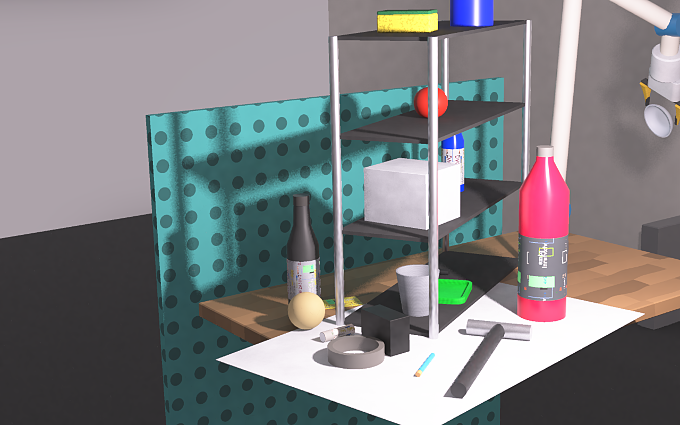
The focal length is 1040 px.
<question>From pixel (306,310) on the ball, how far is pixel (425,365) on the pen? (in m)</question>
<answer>Straight line: 0.27m.</answer>
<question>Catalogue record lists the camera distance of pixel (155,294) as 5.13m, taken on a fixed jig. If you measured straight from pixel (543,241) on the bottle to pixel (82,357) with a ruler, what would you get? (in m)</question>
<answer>Straight line: 2.84m.</answer>
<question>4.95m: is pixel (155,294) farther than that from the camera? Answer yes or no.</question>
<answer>Yes</answer>
